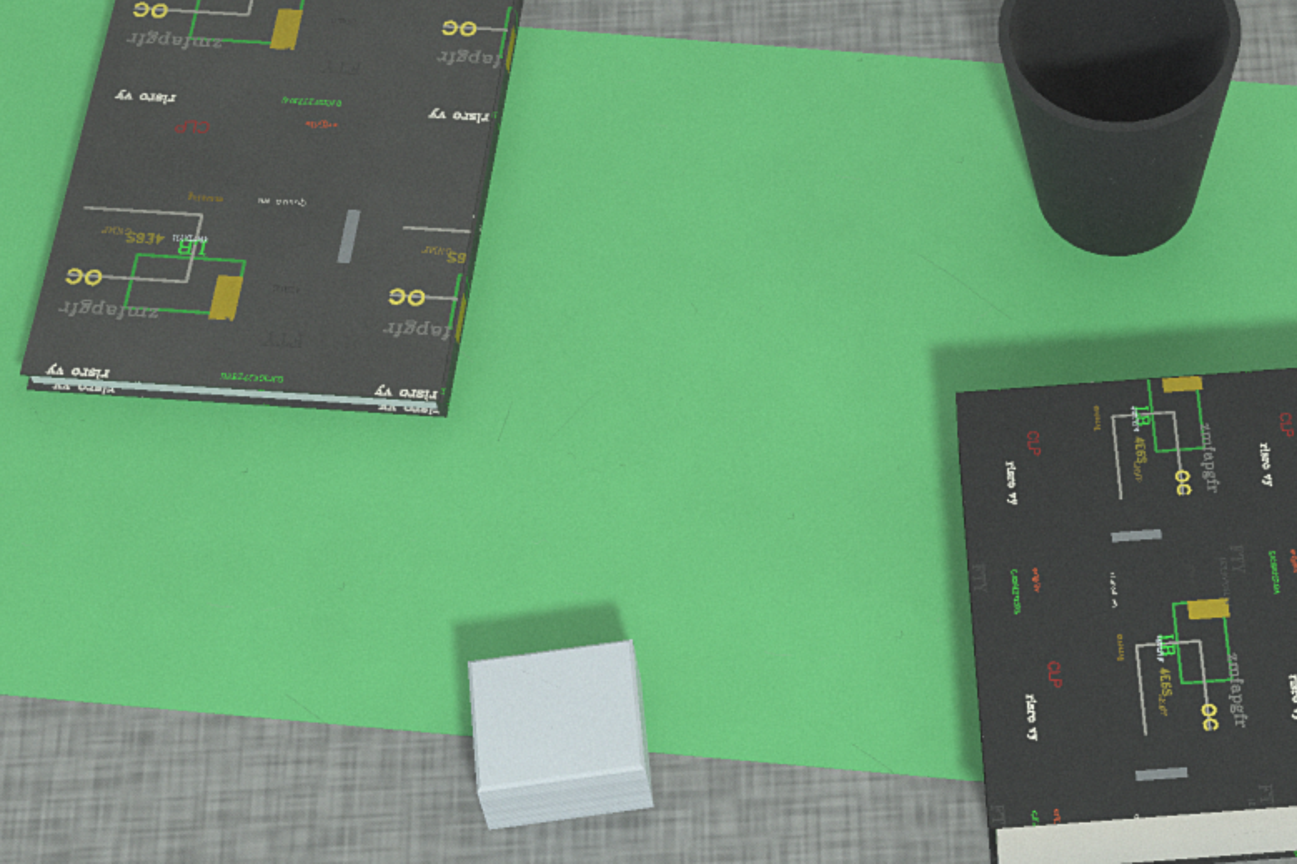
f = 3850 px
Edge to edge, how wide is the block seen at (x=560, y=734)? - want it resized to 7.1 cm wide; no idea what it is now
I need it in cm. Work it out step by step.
Distance ≈ 97.6 cm
Edges: (474, 746), (644, 723)
Apparent span = √((644 − 474)² + (746 − 723)²) = 172 px
True span = distance × apparent span / focal length = 97.6 × 172 / 3850 = 4.4 cm
